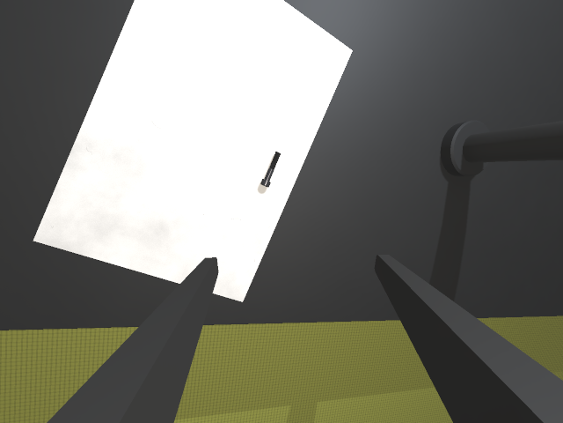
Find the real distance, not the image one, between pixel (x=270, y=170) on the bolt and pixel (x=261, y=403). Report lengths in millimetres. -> about 1396 millimetres
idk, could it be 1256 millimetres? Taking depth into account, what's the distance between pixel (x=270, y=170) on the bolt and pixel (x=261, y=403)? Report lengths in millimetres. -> about 1396 millimetres
